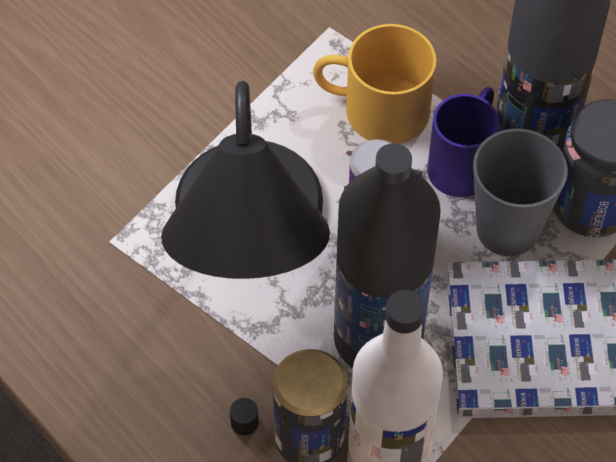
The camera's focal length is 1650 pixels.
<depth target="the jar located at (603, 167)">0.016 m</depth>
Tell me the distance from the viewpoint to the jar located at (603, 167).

About 1.57 m, going by the photo. Is 0.016 m a typo?

